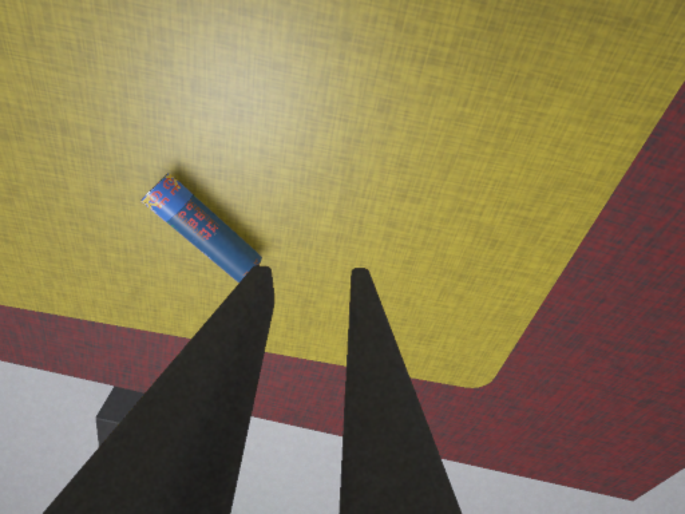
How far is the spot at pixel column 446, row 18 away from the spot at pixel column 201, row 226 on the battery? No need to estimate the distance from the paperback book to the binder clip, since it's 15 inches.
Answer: 6.1 inches
